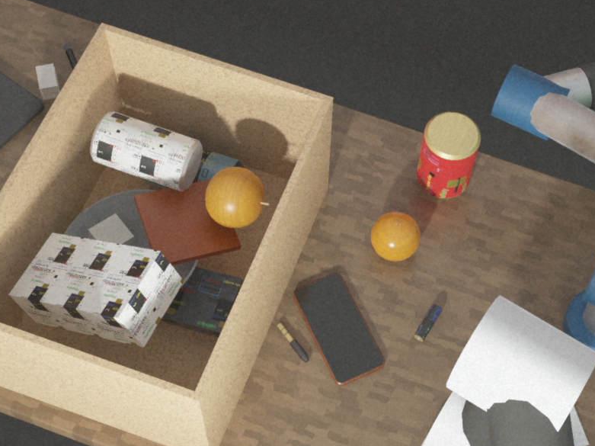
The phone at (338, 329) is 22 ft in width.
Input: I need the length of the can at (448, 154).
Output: 0.4 ft
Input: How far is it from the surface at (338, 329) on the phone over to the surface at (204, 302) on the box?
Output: 0.6 ft
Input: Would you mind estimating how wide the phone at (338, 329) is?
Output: 22 ft can't be right. It looks like about 0.2 ft.
